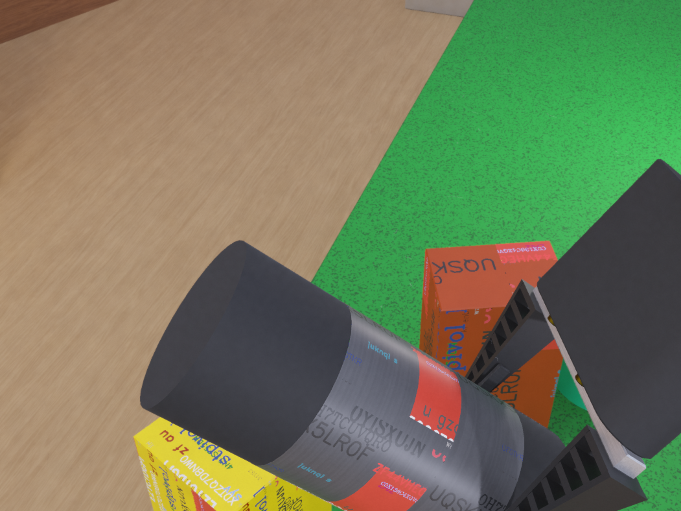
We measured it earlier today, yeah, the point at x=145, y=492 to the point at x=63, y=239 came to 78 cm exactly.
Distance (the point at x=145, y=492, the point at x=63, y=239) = 78 cm.
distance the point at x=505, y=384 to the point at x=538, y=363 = 3 cm.
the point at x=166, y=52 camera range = 278.8 cm.
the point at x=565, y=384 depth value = 70.6 cm.
